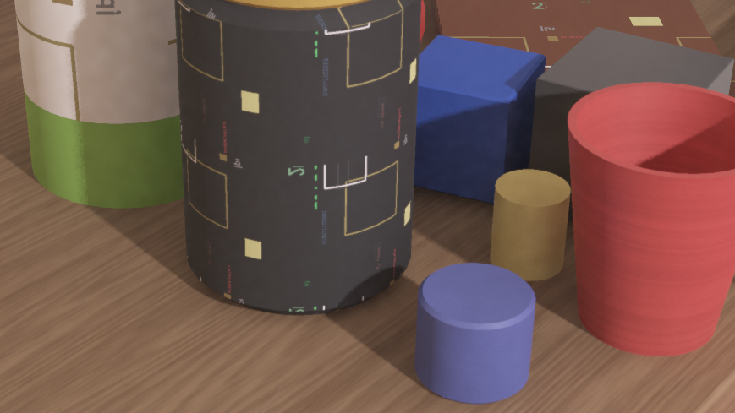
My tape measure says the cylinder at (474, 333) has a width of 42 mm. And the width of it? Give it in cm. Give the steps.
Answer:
Real span ~ 4.2 cm, as given
There's nothing to calculate: the width is 4.2 cm.
